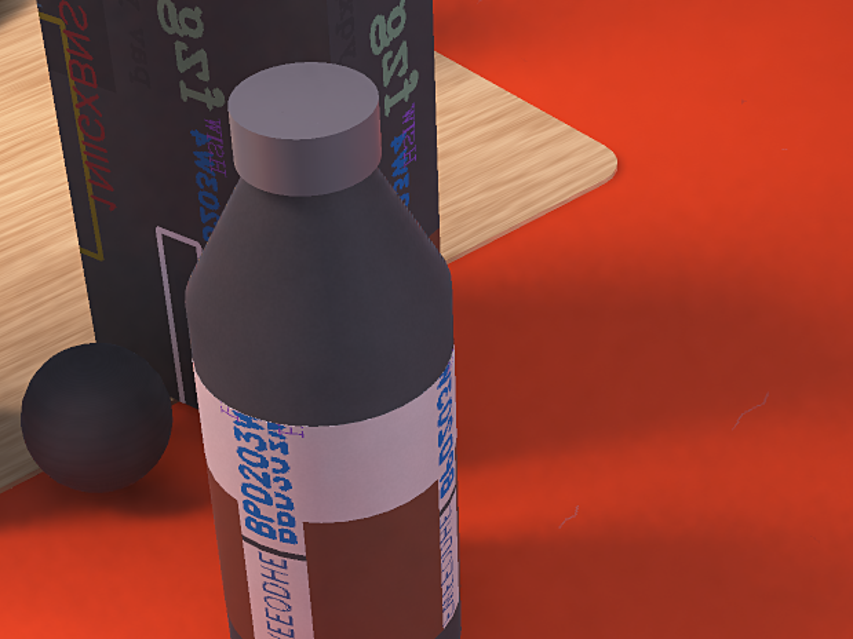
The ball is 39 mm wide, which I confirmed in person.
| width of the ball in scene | 39 mm |
